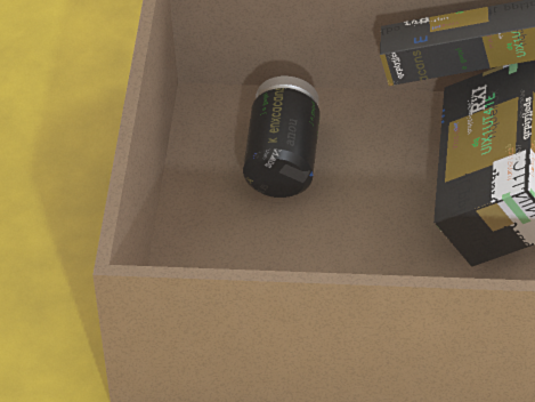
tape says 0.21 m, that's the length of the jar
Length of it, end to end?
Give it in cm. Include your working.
Physical size = 21.0 cm (as stated)
No estimate is needed, so the answer is 21.0 cm.
